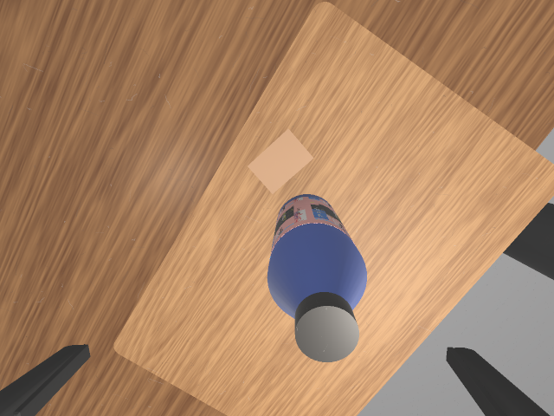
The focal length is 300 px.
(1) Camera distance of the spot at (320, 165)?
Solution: 31.3 cm.
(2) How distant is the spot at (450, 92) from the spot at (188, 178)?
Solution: 27.9 cm.
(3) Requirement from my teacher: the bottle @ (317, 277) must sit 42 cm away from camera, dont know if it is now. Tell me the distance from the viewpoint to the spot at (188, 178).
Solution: 32.4 cm.
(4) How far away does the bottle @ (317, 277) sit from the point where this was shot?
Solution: 16.3 cm.
